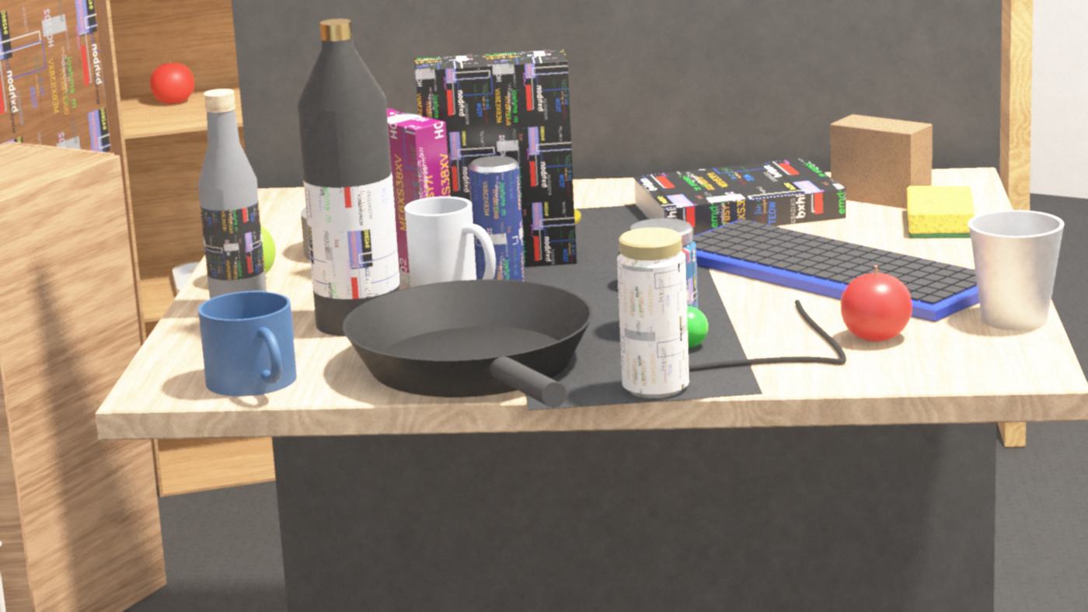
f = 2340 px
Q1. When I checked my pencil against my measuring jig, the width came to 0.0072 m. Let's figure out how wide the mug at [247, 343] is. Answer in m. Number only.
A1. 0.09

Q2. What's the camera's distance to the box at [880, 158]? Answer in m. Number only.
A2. 2.67

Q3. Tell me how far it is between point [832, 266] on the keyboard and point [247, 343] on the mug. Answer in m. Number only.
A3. 0.63

